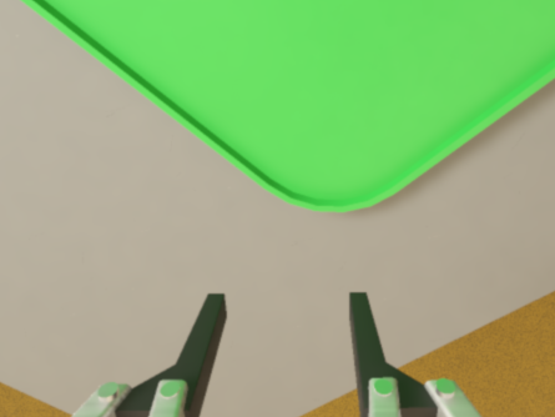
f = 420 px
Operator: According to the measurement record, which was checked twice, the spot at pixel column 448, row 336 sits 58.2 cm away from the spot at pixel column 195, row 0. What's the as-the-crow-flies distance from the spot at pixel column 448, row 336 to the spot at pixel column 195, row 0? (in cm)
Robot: 58.2 cm.
